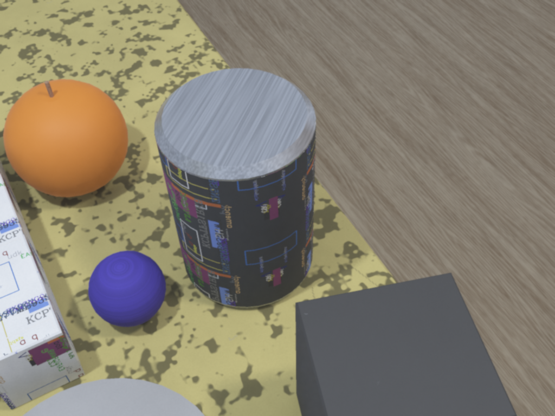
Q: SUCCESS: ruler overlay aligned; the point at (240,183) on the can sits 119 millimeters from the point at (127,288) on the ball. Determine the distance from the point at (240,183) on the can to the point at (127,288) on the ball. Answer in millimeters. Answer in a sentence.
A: Measured point to point, the point at (240,183) on the can and the point at (127,288) on the ball are 119 millimeters apart.
